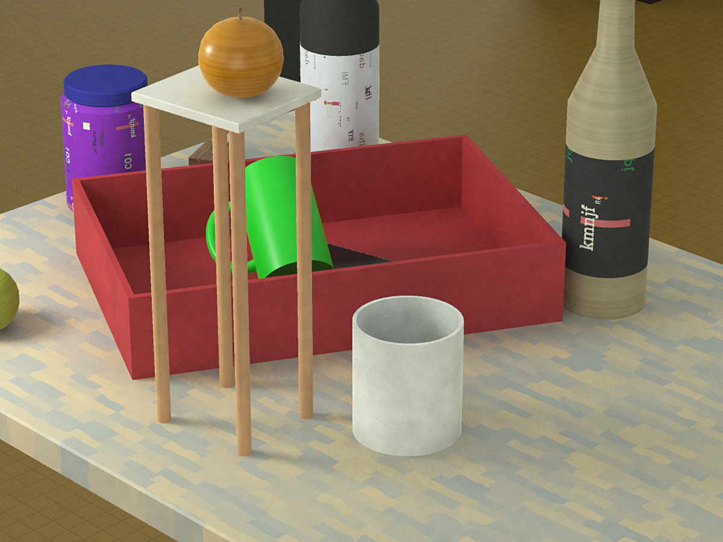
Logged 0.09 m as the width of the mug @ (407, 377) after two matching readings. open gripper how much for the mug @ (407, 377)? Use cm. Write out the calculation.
Real span = 9.0 cm (given)
No estimate is needed, so the answer is 9.0 cm.
